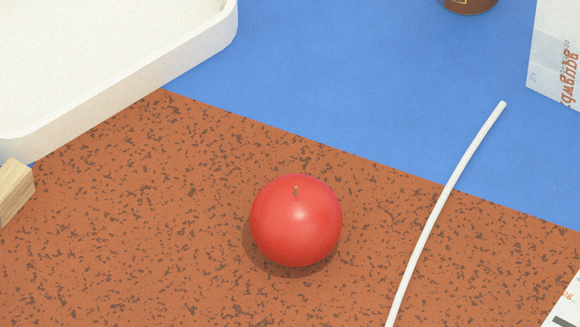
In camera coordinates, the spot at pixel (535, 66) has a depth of 1.68 m.
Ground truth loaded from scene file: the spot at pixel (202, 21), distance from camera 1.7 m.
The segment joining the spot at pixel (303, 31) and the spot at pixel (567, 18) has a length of 0.22 m.
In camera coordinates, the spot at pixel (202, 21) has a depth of 1.7 m.
